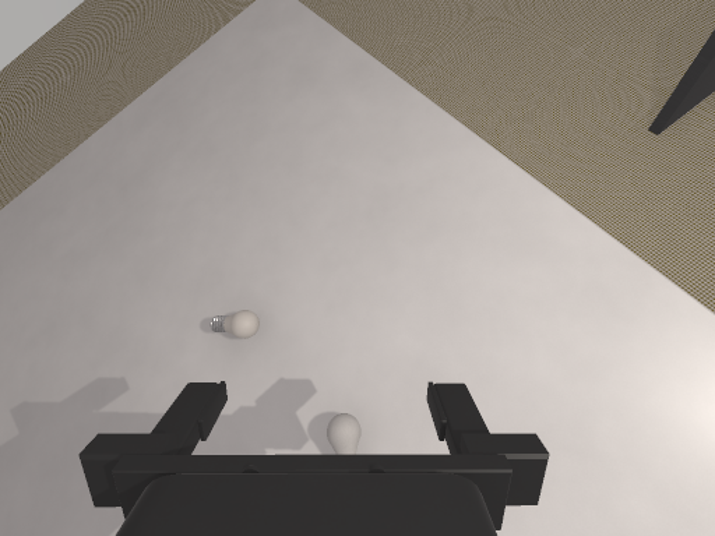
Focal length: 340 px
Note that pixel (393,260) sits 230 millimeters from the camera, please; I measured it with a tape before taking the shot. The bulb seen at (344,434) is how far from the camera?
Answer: About 183 millimeters
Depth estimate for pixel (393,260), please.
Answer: 230 millimeters
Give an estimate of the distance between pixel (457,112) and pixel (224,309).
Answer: About 1227 millimeters
